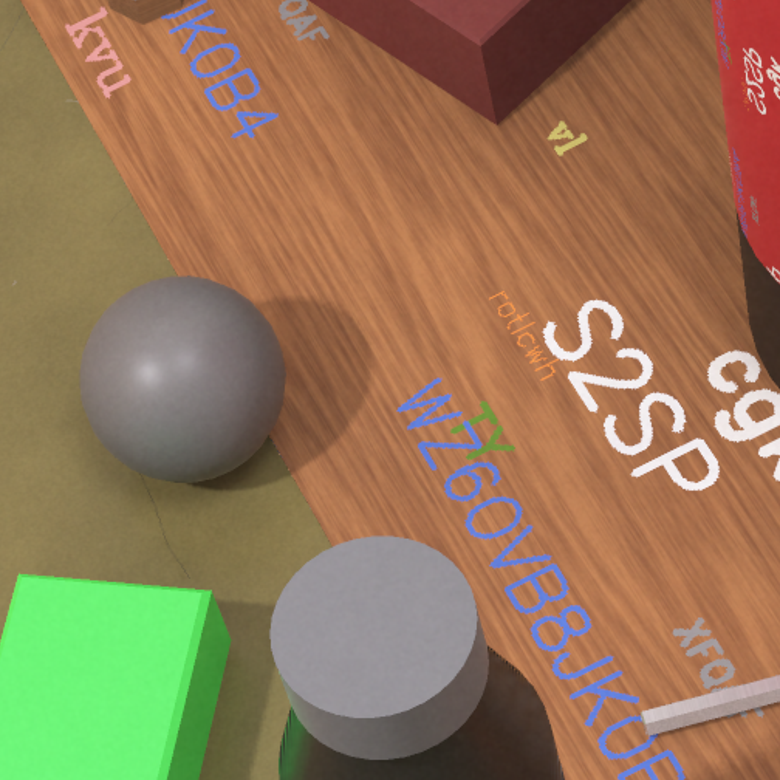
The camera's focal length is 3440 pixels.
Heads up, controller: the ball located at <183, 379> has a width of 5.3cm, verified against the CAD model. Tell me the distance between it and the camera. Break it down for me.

Real size ~ 5.3 cm, as given
Opposite edges: (81, 379), (285, 379)
Apparent size = 285 - 81 = 204 px
Distance = focal length * real size / apparent size = 3440 * 5.3 / 204 = 89.4 cm
